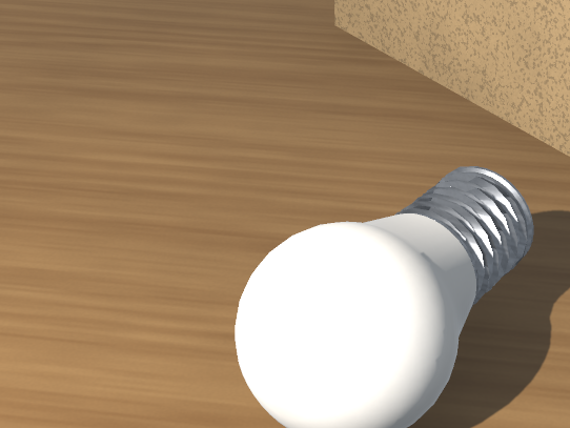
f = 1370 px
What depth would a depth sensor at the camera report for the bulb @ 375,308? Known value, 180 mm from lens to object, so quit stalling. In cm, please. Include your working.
Distance ≈ 18.0 cm (as stated)
There's nothing to calculate: the depth is 18.0 cm.
